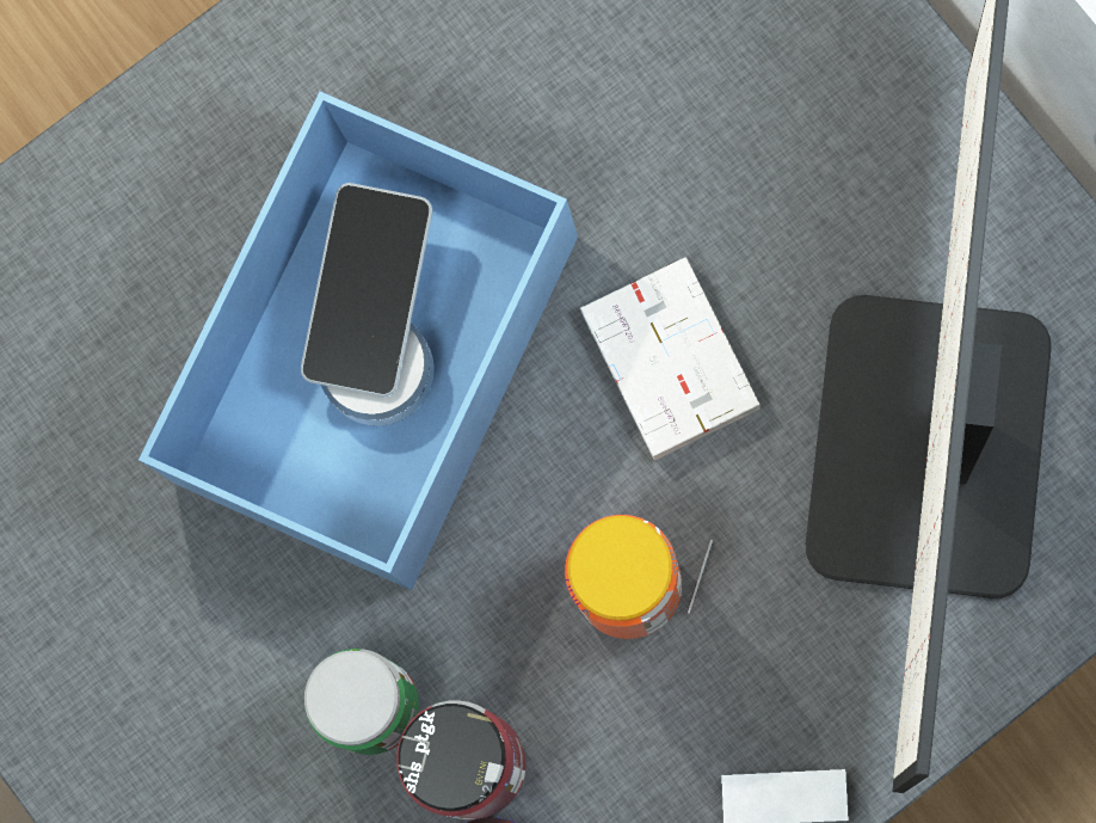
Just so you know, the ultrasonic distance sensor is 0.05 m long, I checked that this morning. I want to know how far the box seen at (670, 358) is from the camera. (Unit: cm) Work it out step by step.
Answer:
Real size ≈ 13.0 cm
Edges: (632, 282), (707, 434)
Size in the image = √((707 - 632)² + (434 - 282)²) = 169 px
Focal length ≈ 2750 px
Distance = focal length × real size / size in the image = 2750 × 13.0 / 169 = 211.5 cm
